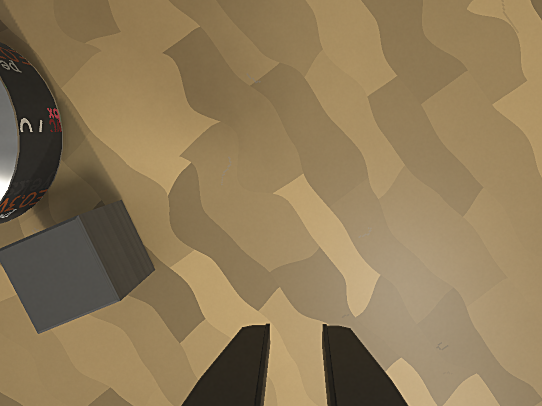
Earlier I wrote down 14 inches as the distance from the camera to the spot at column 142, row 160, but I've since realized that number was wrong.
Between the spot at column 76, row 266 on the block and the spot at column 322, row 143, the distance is 4.3 inches.
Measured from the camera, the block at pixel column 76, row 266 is 5.9 inches away.
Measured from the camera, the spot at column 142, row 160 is 7 inches away.
